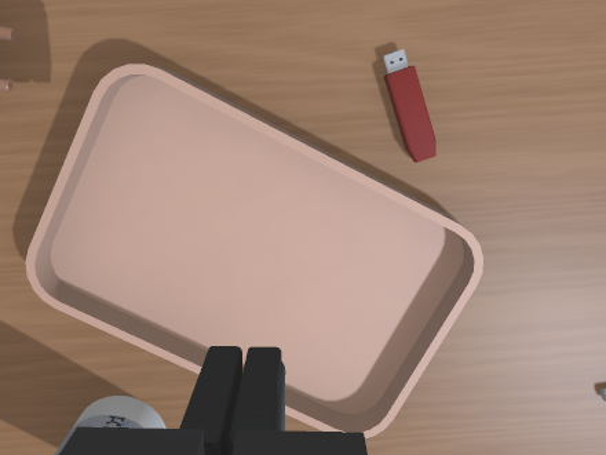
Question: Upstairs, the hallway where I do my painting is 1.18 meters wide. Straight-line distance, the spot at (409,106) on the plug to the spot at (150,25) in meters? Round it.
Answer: 0.1 meters

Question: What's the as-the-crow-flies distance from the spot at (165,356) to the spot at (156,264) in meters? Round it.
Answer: 0.04 meters

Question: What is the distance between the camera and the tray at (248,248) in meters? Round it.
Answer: 0.23 meters

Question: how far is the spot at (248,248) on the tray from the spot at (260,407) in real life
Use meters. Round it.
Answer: 0.15 meters

